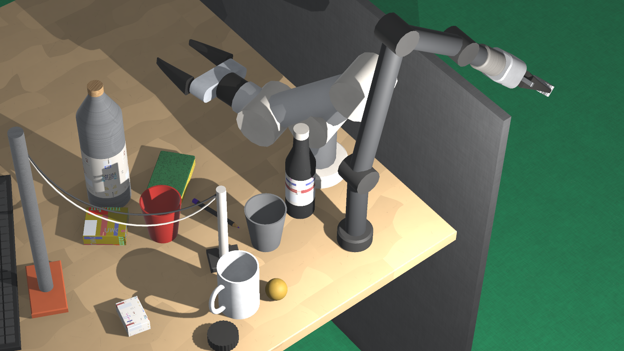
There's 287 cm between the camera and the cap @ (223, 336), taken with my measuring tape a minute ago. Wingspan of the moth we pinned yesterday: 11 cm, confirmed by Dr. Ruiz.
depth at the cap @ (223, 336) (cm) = 287
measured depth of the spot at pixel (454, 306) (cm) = 344
